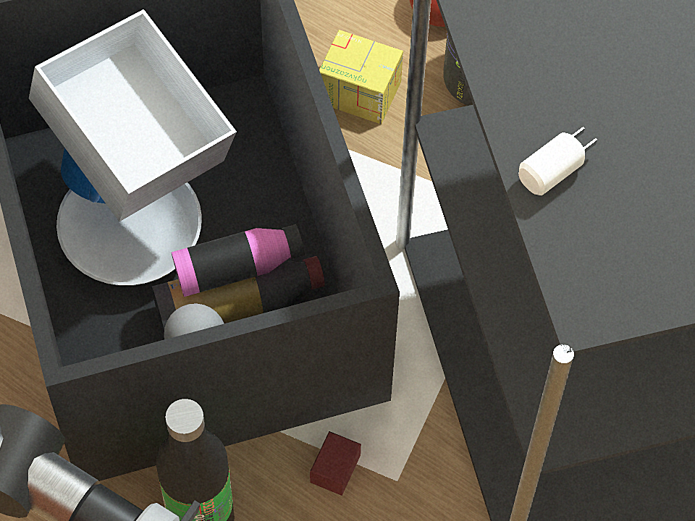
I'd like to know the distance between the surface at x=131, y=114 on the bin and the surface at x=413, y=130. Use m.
0.27m
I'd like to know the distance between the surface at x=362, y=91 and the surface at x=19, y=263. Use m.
0.45m
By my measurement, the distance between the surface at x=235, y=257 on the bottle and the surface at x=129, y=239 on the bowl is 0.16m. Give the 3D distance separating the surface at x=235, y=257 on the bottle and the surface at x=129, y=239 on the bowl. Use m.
0.16m
